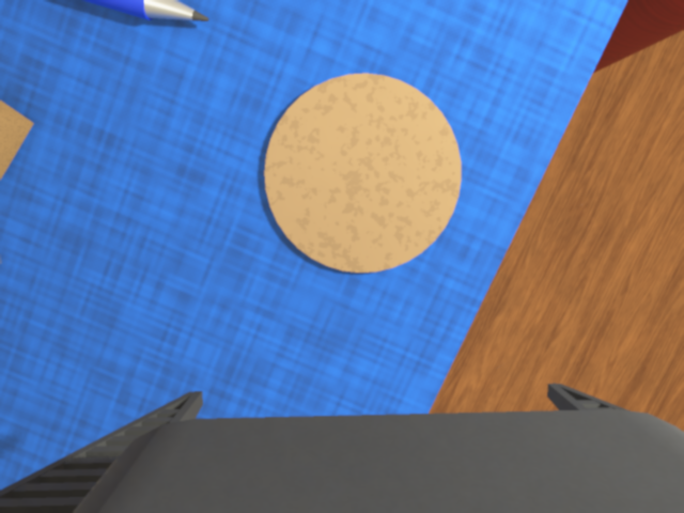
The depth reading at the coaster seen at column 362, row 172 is 22 centimetres.
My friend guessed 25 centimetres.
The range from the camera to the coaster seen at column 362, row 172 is 22 centimetres.
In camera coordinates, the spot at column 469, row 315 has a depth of 23 centimetres.
